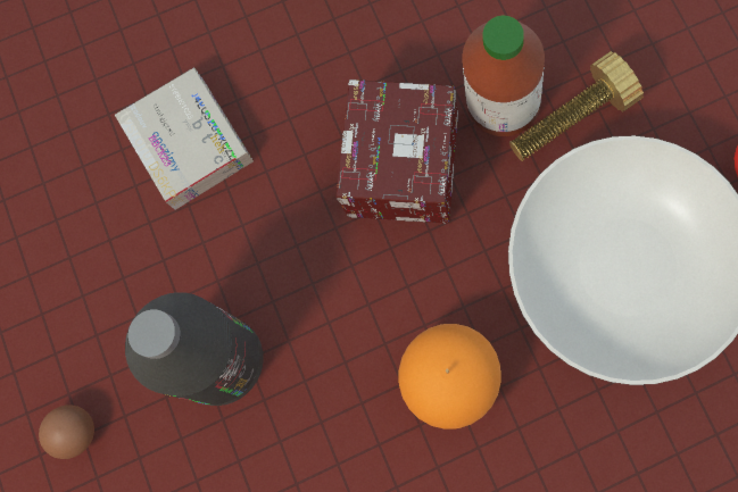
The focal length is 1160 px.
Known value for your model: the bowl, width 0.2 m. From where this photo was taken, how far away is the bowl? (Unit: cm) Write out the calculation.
Real size ≈ 20.0 cm (your figure)
Edge pixels: (544, 171), (722, 349)
Size in pixels = √((722 - 544)² + (349 - 171)²) = 252 px
Depth = focal length · real size / size in pixels = 1160 · 20.0 / 252 = 92.1 cm
